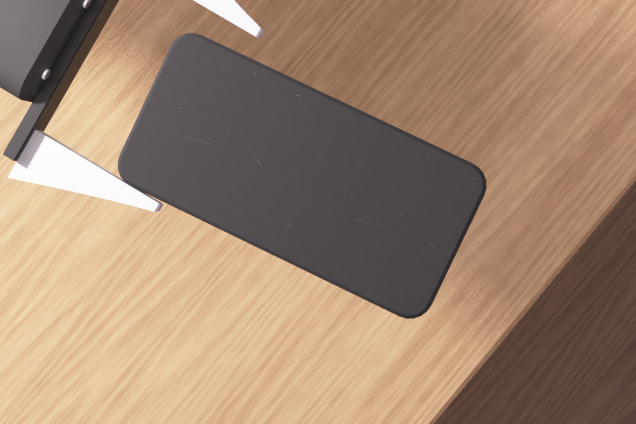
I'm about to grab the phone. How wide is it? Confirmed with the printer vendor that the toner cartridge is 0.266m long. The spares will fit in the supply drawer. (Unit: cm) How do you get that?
Depth ≈ 81.4 cm
Opposite edges: (264, 251), (337, 99)
Size in pixels = √((337 - 264)² + (251 - 99)²) = 169 px
Focal length ≈ 1980 px
Physical size = depth × size in pixels / focal length = 81.4 × 169 / 1980 = 6.9 cm
